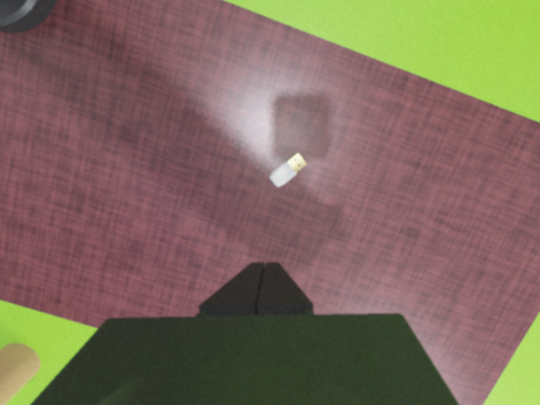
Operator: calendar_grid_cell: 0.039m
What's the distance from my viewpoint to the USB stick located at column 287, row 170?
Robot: 0.265m.
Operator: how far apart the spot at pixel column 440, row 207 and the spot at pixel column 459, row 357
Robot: 0.163m.
